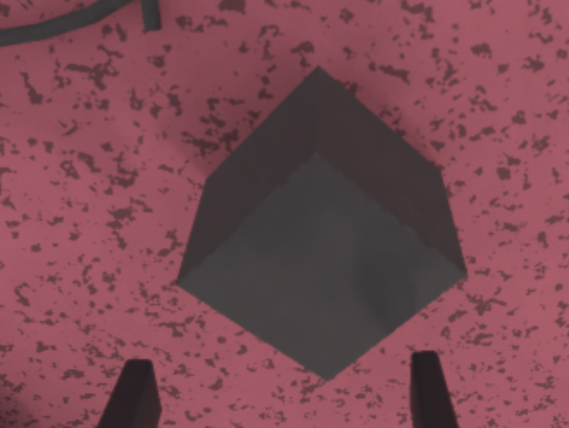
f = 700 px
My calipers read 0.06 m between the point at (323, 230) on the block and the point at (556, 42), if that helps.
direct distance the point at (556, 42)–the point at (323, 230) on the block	0.06 m
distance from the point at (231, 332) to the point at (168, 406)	0.03 m
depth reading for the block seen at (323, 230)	0.11 m
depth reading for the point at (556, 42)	0.13 m
